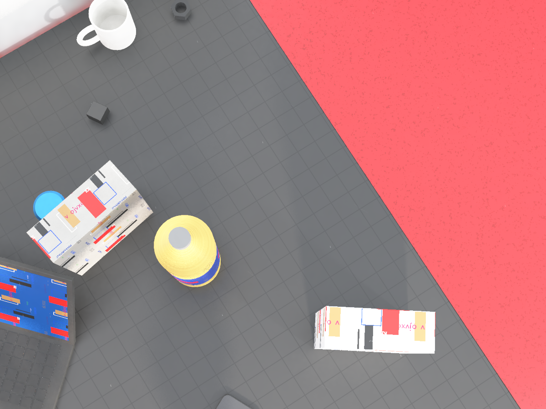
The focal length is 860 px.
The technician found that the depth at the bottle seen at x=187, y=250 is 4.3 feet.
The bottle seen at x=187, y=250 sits 4.3 feet from the camera.
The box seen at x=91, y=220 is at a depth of 4.6 feet.
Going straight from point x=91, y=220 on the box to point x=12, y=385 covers 1.3 feet.
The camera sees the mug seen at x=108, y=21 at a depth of 5.5 feet.
